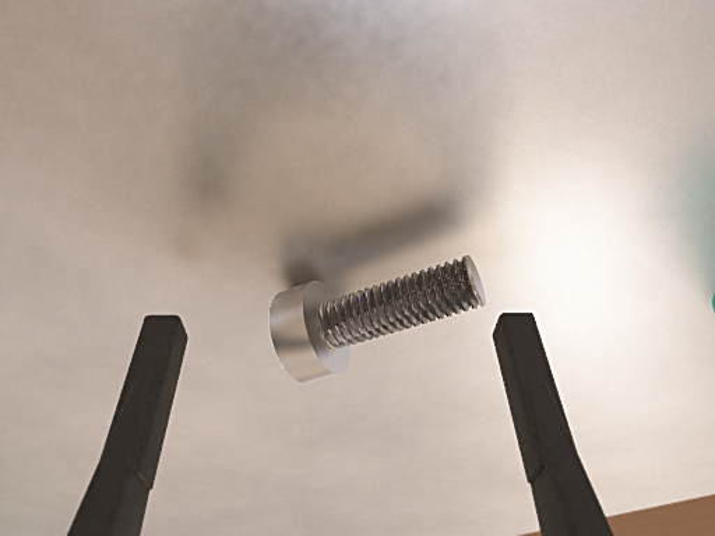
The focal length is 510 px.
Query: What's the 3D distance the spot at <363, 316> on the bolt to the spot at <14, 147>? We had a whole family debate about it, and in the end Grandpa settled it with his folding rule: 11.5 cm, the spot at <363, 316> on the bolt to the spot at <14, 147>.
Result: 11.5 cm.
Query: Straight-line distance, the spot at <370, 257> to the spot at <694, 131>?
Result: About 10.4 cm.
